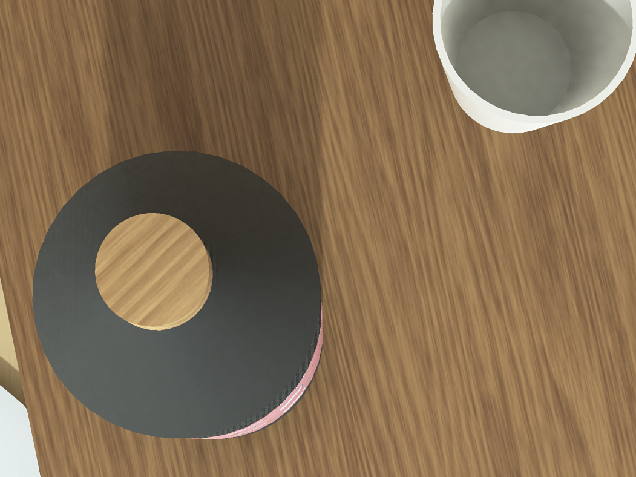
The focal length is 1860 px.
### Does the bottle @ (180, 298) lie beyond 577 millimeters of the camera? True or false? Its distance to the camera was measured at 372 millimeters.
False

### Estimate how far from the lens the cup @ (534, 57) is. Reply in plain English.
The distance from the camera to the cup @ (534, 57) is 615 millimeters.

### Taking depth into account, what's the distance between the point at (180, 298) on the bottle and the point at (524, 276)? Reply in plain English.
The direct distance between the point at (180, 298) on the bottle and the point at (524, 276) works out to 256 millimeters.

